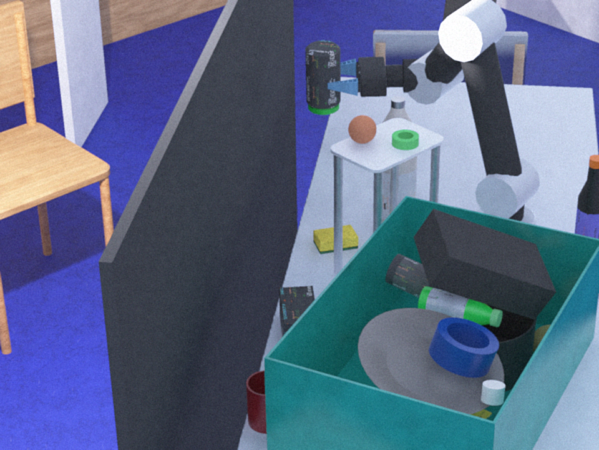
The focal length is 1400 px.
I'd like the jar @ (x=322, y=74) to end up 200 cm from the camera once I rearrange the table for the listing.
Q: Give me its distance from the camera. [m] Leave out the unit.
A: 3.13
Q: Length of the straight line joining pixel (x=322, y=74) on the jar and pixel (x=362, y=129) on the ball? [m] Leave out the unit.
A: 0.4
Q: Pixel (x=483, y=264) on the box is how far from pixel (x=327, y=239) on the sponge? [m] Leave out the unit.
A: 0.6
